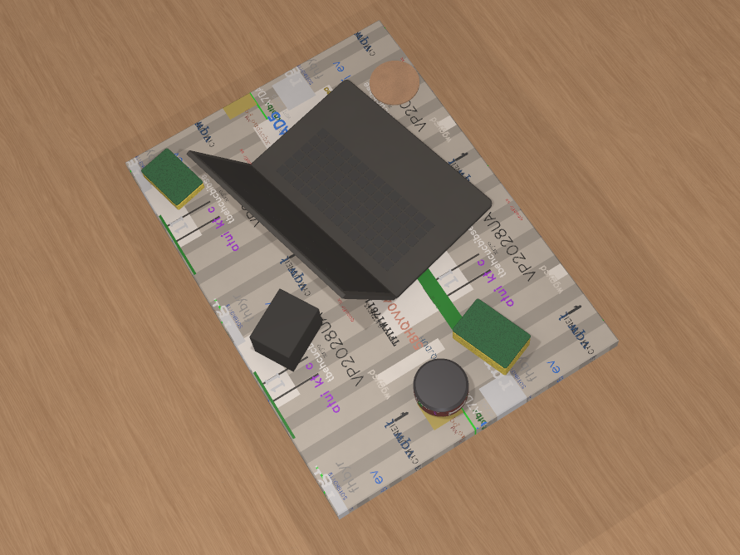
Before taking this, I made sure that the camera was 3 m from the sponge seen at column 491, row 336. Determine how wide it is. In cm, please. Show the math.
Distance from the camera ~ 300.0 cm (given)
Opposite edges: (477, 355), (504, 317)
Apparent size = sqrt((504 - 477)**2 + (355 - 317)**2) = 47 px
Focal length ~ 1410 px
Physical size = distance from the camera * apparent size / focal length = 300.0 * 47 / 1410 = 10.0 cm
